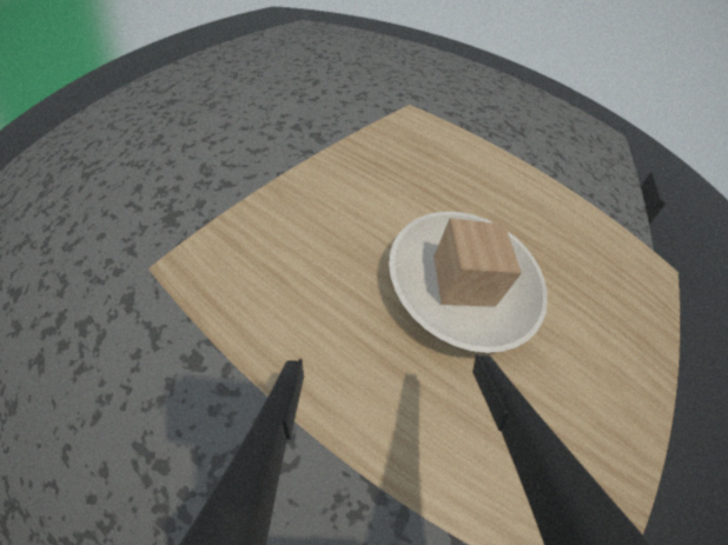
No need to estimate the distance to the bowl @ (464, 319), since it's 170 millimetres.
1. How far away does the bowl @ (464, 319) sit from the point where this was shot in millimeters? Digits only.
170
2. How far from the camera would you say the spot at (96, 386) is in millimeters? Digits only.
126
